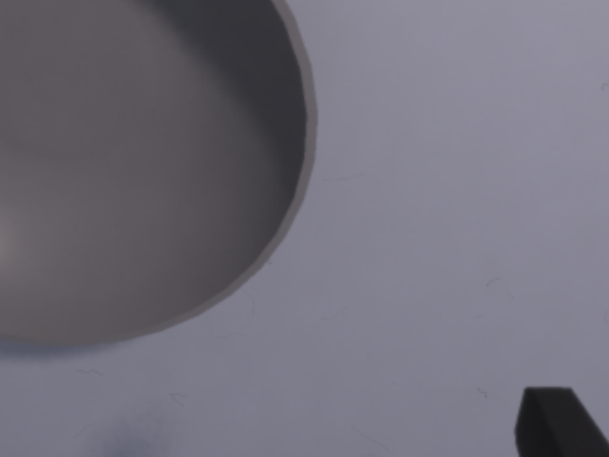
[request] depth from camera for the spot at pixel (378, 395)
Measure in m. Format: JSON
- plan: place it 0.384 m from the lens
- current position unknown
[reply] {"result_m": 0.346}
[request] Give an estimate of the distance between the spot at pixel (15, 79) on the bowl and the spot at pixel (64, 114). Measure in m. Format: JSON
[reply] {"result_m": 0.019}
